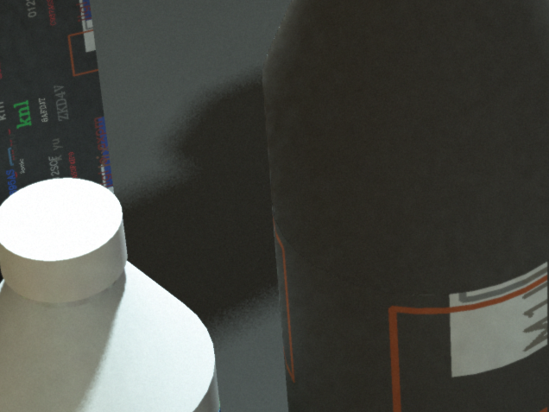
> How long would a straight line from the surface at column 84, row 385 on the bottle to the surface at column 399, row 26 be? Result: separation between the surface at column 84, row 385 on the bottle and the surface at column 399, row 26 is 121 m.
It looks closer to 121 mm, so I'd double-check that 121 m.
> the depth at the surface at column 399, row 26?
599 mm
